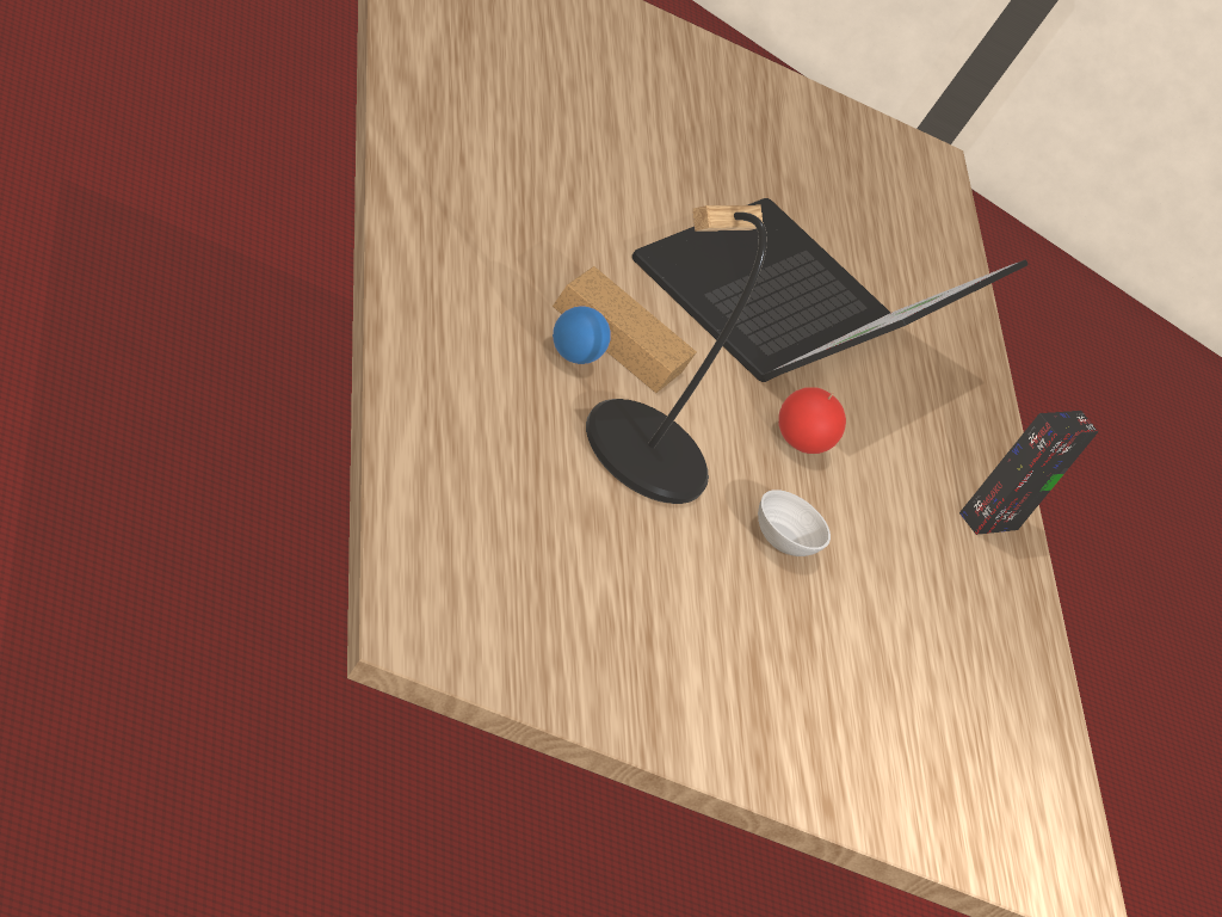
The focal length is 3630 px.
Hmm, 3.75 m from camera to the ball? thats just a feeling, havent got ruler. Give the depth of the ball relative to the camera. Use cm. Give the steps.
Physical size ≈ 6.6 cm
Edges: (556, 348), (607, 322)
Apparent size = √((607 − 556)² + (348 − 322)²) = 57 px
Distance from the camera = focal length × physical size / apparent size = 3630 × 6.6 / 57 = 420.3 cm
